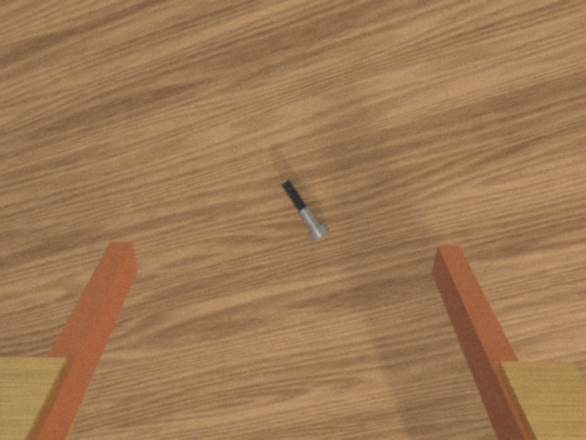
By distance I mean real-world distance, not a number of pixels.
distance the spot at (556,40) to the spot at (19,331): 382 mm
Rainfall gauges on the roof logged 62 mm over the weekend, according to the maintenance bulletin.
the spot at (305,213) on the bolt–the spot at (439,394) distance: 140 mm
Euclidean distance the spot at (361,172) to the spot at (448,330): 108 mm
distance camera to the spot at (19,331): 339 mm
